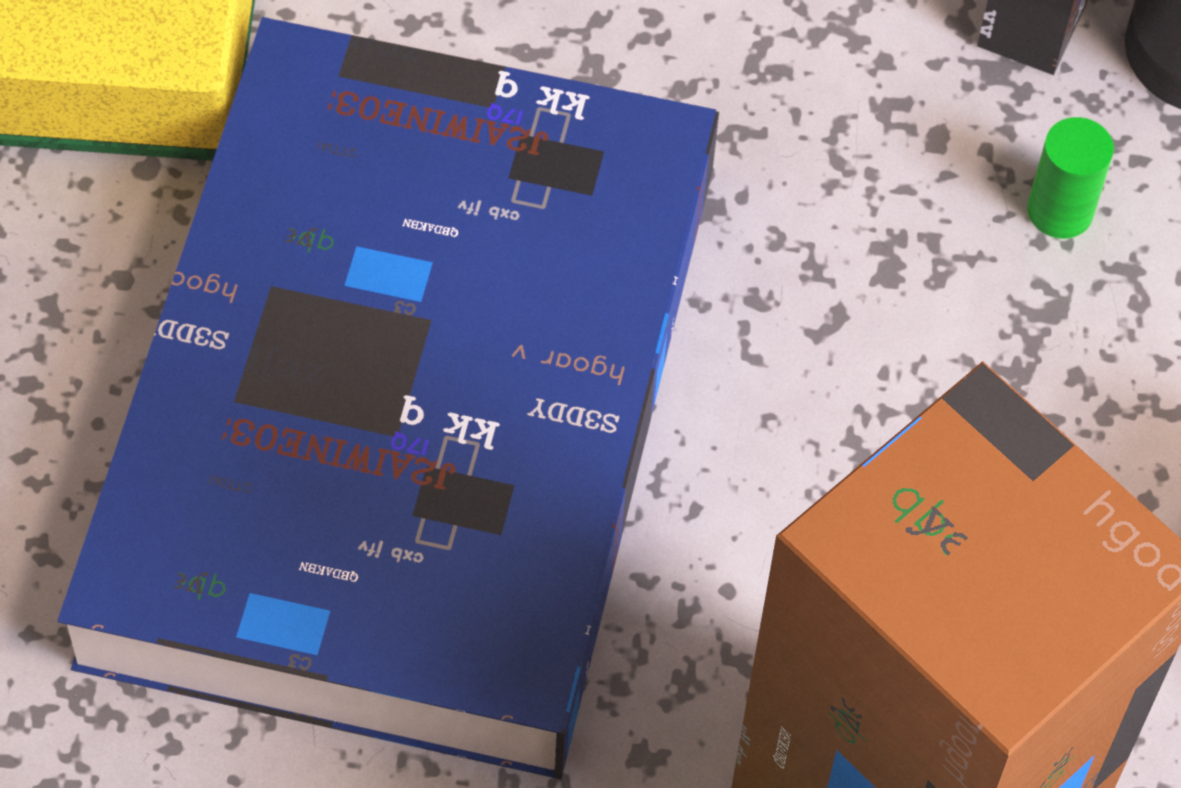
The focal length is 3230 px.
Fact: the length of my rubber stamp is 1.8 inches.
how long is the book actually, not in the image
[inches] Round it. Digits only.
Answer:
8
